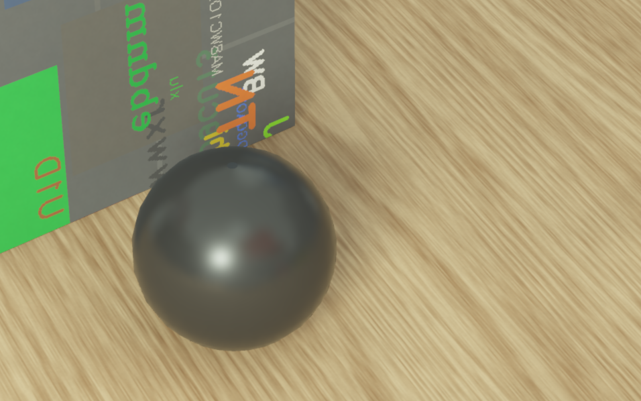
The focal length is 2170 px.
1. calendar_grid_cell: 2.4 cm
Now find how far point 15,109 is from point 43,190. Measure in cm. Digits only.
2.3
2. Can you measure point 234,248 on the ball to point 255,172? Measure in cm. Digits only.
1.6
